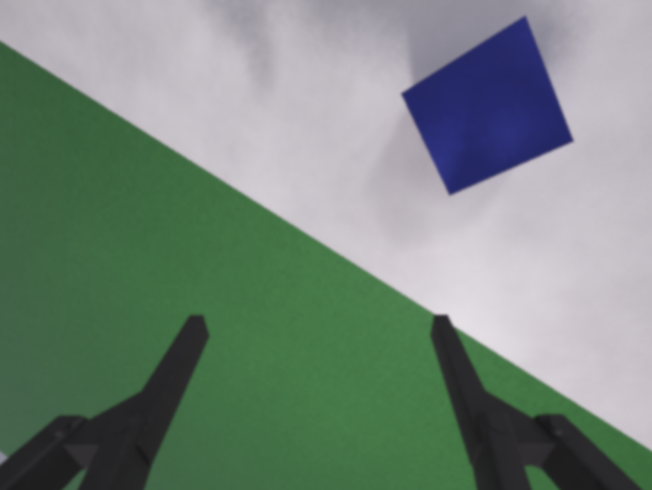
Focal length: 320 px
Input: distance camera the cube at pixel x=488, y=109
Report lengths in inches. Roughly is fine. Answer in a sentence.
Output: I'd estimate 4 in.
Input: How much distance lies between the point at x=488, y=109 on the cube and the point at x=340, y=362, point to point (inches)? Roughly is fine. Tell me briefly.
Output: approx 46 in
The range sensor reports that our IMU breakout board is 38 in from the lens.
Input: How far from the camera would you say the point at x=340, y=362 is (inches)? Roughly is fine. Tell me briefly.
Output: 47 in, roughly.
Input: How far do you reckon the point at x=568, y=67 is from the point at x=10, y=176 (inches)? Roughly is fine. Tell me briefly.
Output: About 78 in apart.
